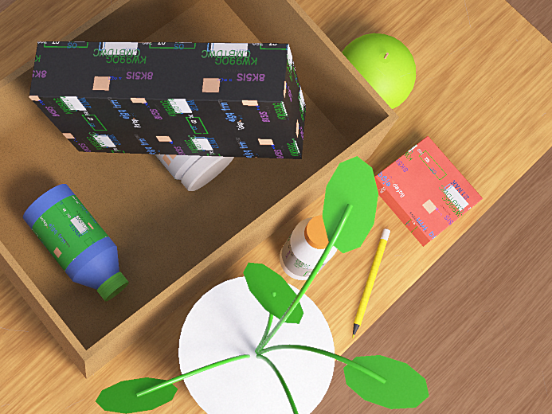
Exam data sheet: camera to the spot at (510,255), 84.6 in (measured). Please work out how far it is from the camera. 84.6 in.
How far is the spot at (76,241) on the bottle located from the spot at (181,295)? 4.5 in.
